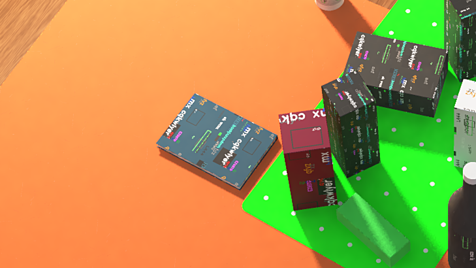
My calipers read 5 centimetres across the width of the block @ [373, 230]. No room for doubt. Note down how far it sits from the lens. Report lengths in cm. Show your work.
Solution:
Real span ≈ 5.0 cm (given)
Edges: (362, 241), (384, 217)
Span in pixels = √((384 - 362)² + (241 - 217)²) = 33 px
Focal length ≈ 1550 px
Distance = focal length · real span / span in pixels = 1550 · 5.0 / 33 = 234.8 cm
